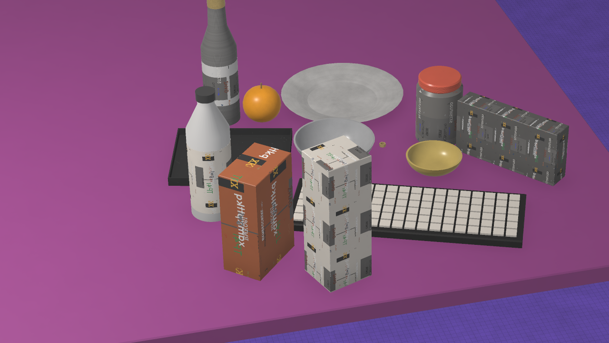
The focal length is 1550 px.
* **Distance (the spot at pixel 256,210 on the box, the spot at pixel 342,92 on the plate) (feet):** 1.9
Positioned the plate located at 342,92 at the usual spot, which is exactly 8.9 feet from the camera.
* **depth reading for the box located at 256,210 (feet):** 7.2
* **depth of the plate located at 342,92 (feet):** 8.9
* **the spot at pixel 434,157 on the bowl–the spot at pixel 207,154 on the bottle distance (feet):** 1.3
